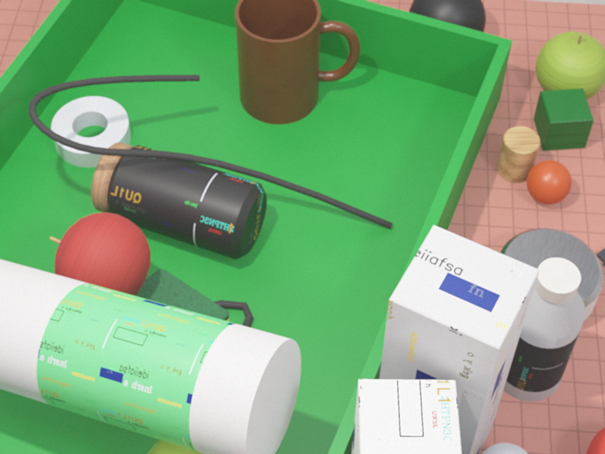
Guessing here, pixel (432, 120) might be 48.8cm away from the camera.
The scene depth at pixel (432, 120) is 105.4cm.
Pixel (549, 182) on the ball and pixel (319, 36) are 23.7cm apart.
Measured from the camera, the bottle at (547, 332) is 80.6cm away.
